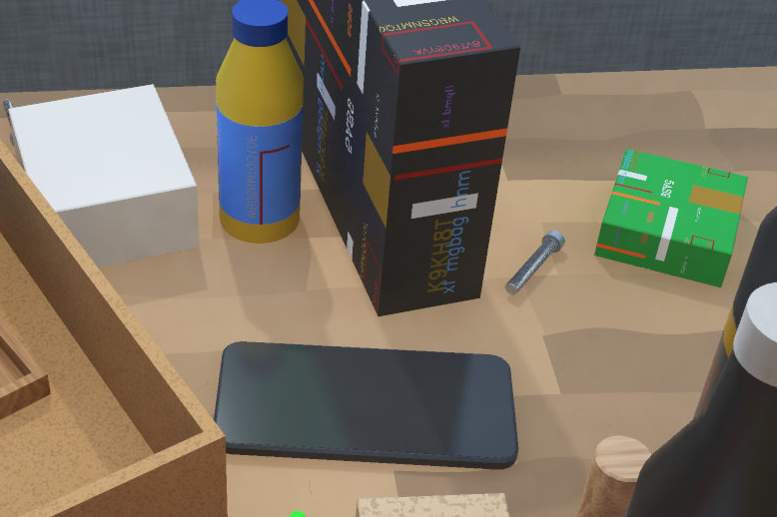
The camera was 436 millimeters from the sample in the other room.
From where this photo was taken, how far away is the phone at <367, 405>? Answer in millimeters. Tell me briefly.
The depth at the phone at <367, 405> is 656 millimeters.
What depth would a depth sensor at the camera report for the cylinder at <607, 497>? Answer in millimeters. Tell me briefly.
The depth at the cylinder at <607, 497> is 562 millimeters.
